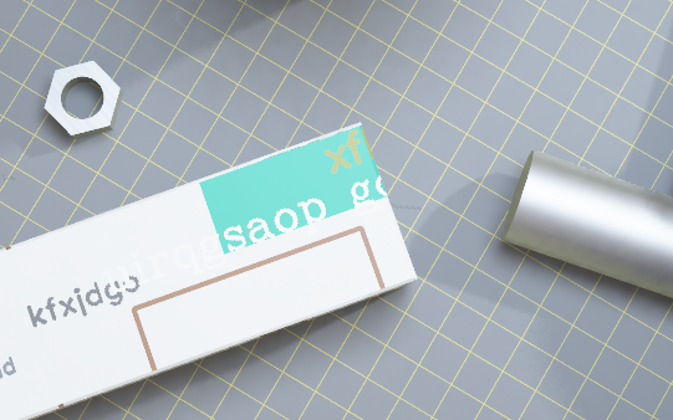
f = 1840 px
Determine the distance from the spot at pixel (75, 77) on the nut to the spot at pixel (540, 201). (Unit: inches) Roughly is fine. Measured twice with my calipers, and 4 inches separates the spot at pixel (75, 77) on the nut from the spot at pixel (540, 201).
4 inches
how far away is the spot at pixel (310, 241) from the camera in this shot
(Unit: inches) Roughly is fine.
~14 inches
